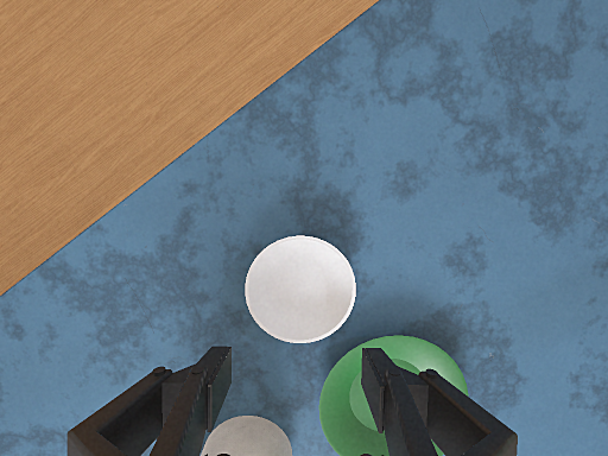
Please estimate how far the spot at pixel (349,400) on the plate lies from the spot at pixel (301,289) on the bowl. 0.123 meters
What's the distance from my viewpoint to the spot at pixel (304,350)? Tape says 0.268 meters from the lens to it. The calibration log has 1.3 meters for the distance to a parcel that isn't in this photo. 0.268 meters
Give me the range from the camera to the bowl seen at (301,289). 0.257 meters
